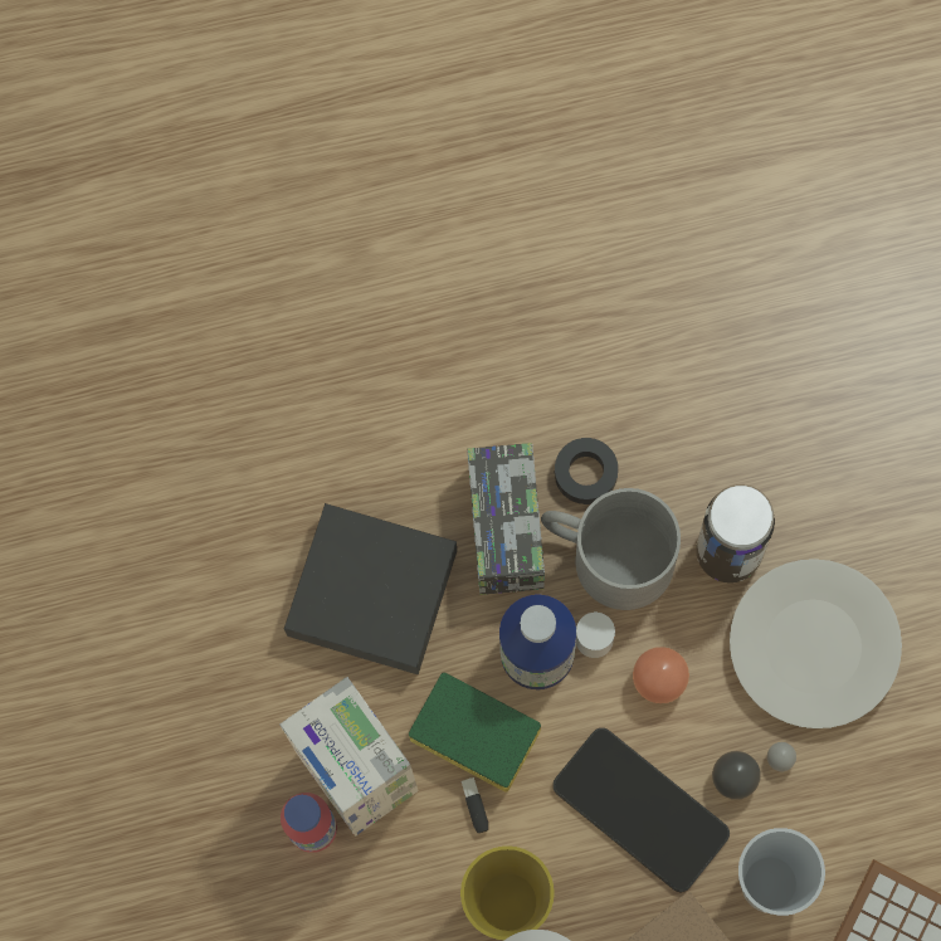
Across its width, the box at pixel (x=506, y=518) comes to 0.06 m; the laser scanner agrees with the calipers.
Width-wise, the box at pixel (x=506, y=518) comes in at 0.06 m.
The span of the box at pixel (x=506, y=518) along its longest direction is 0.14 m.
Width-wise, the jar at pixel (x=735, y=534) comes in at 0.06 m.
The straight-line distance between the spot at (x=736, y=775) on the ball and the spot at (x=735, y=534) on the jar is 0.22 m.
